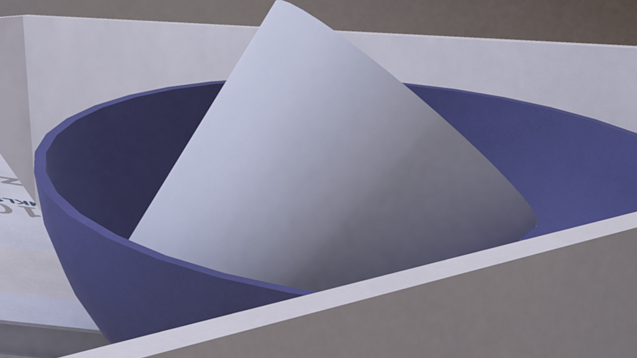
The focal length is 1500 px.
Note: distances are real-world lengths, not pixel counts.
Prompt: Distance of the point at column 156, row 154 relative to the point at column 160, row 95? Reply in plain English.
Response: Straight-line distance, the point at column 160, row 95 to the point at column 156, row 154: 1.8 cm.

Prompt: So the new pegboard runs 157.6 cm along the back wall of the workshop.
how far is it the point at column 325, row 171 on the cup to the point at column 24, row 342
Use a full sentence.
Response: The Euclidean distance from the point at column 325, row 171 on the cup to the point at column 24, row 342 measures 11 cm.

